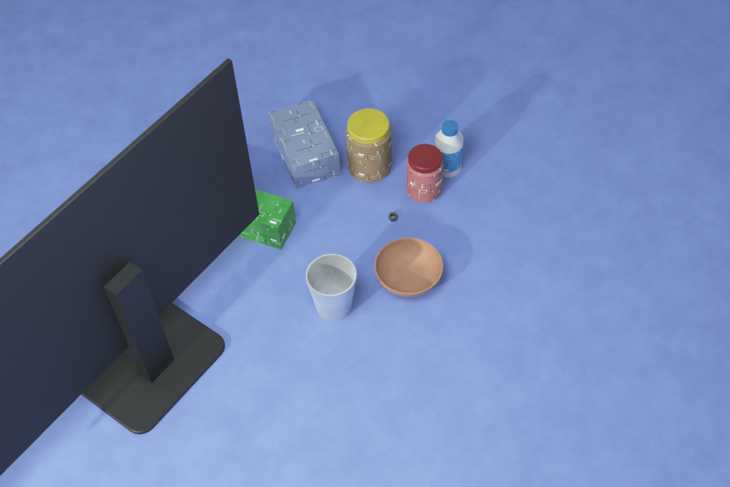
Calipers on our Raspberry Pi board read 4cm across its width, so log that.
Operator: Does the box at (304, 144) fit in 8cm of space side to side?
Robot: No.
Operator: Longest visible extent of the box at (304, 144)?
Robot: Approx. 16cm.
